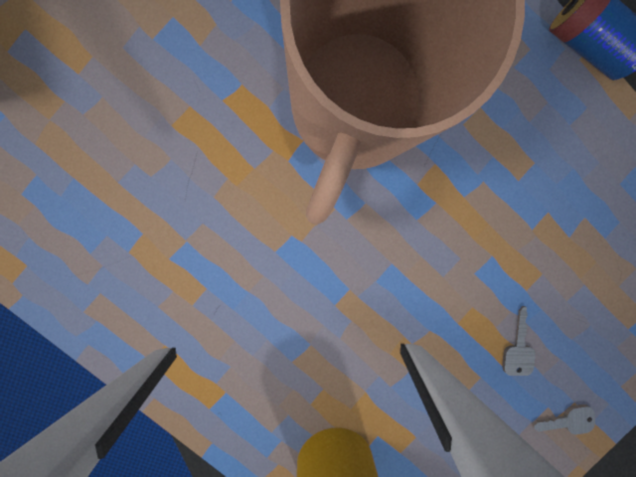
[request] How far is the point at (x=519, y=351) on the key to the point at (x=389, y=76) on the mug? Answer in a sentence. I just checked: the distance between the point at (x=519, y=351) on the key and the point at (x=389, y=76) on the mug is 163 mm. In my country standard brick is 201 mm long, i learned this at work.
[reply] No need to estimate: it's 163 mm.
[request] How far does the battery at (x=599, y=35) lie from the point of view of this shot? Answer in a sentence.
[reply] It's 138 mm away.
